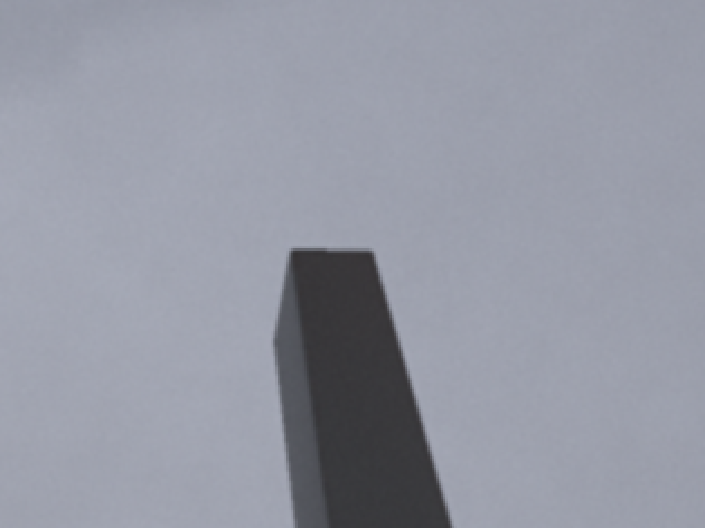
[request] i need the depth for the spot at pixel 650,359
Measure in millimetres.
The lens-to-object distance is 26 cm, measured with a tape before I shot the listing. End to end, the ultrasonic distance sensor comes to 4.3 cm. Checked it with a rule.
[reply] 260 mm
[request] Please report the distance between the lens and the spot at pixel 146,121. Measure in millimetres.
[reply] 213 mm
